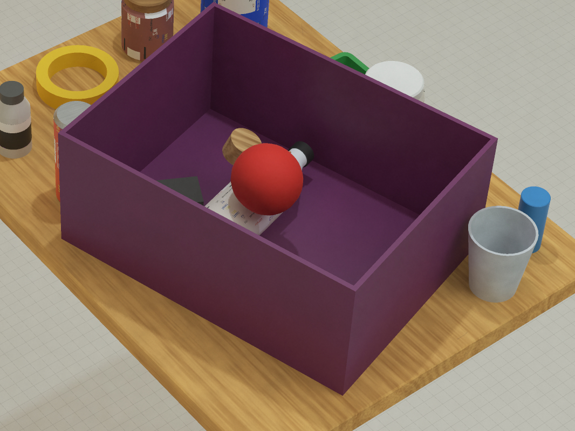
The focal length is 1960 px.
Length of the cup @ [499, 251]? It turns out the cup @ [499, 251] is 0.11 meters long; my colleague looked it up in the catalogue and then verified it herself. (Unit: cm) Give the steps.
Real size = 11.0 cm (as stated)
Answer: 11.0 cm
